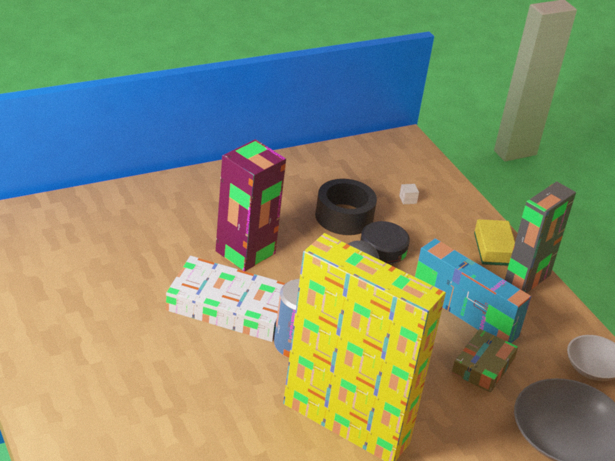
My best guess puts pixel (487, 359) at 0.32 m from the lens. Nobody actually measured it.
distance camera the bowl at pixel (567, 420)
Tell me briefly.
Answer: That's 1.73 m.
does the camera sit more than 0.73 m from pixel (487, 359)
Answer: yes
